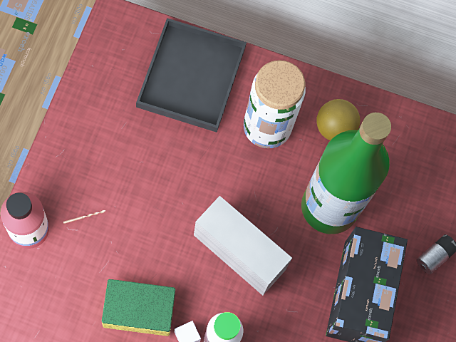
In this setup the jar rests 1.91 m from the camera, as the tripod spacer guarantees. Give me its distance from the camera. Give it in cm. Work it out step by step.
Distance from the camera: about 191.0 cm (given)
There's nothing to calculate: the depth is 191.0 cm.
